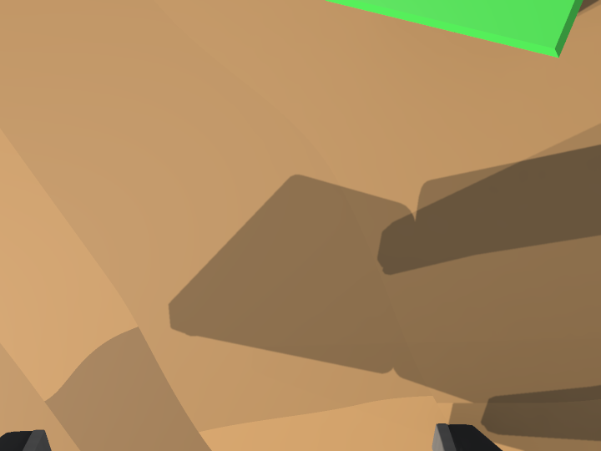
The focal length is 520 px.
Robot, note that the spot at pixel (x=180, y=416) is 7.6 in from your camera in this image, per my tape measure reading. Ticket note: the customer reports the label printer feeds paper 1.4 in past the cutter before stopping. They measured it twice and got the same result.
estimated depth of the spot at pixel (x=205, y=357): 6.9 in.
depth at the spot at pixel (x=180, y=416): 7.6 in.
